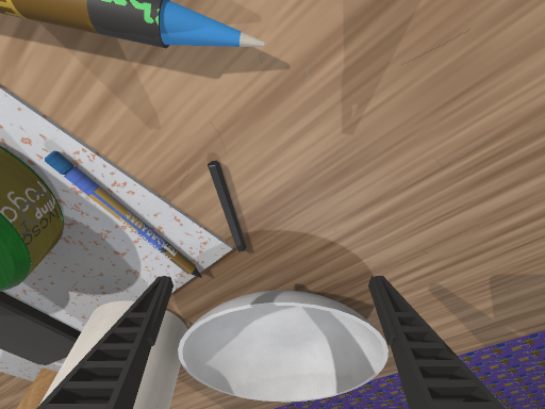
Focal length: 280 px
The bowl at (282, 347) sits 24.1 centimetres from the camera.
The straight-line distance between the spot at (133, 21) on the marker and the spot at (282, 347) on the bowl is 24.1 centimetres.
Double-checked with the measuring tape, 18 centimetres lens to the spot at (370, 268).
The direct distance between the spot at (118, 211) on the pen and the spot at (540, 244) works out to 23.6 centimetres.
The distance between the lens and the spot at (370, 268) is 18 centimetres.
